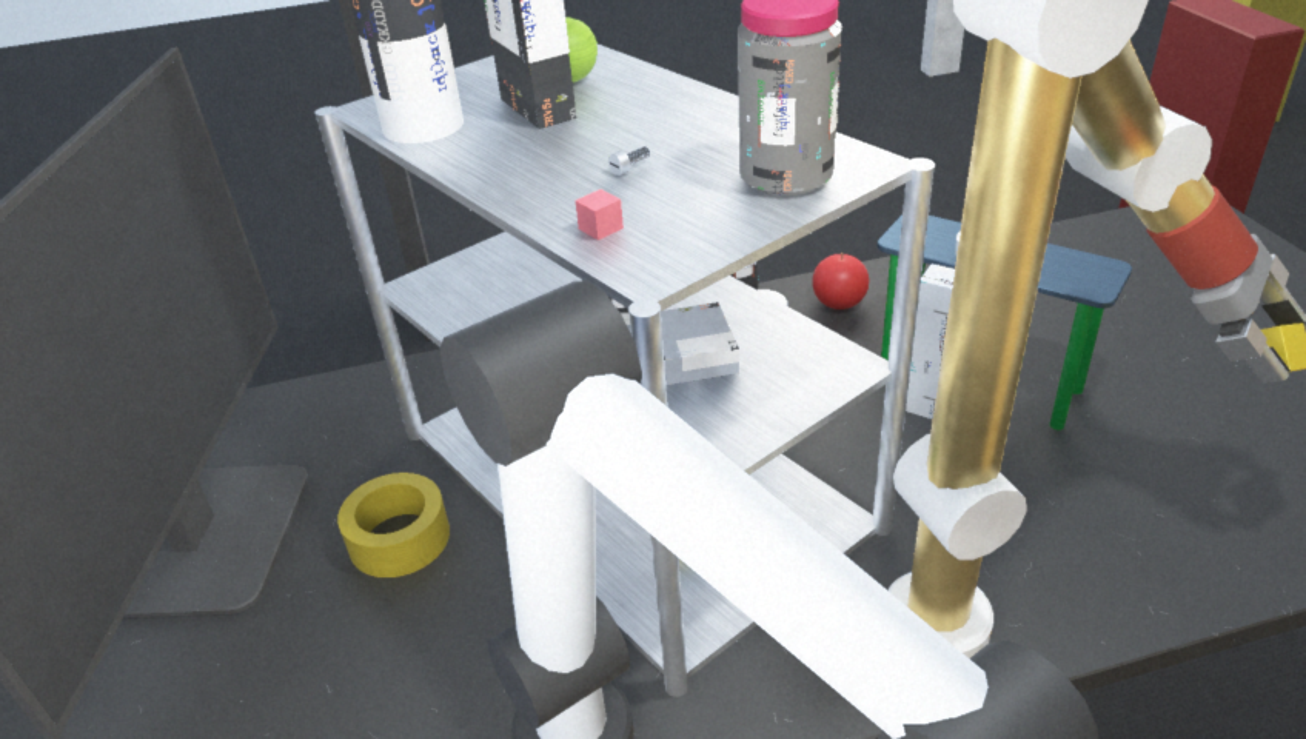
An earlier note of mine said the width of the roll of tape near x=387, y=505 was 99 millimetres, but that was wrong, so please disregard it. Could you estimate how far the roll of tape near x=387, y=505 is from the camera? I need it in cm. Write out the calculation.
Physical span ≈ 10.7 cm
Opposite edges: (344, 541), (443, 508)
Span in the image = sqrt((443 - 344)^2 + (541 - 508)^2) = 104 px
Focal length ≈ 990 px
Depth = focal length * physical span / span in the image = 990 * 10.7 / 104 = 101.9 cm
